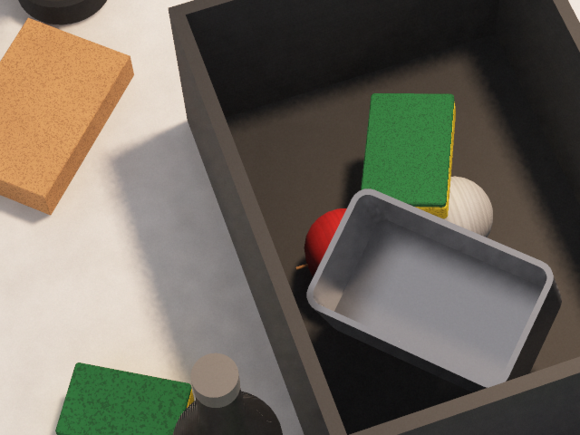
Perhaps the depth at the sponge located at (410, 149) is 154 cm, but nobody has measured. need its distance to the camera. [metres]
About 1.37 m
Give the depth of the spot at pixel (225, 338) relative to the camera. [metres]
About 1.39 m
